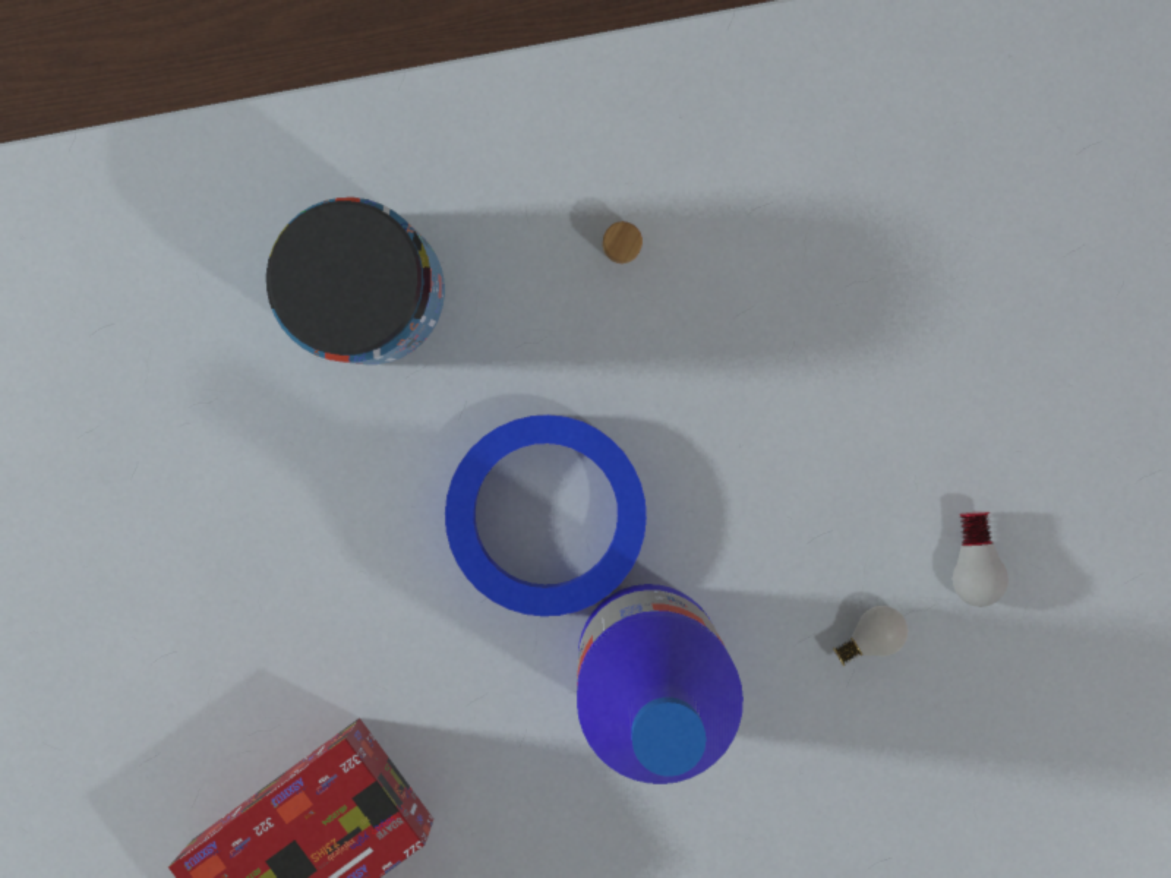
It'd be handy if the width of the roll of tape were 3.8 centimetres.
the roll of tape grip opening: 10.5 centimetres
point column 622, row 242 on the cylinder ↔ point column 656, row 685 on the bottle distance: 29.9 centimetres
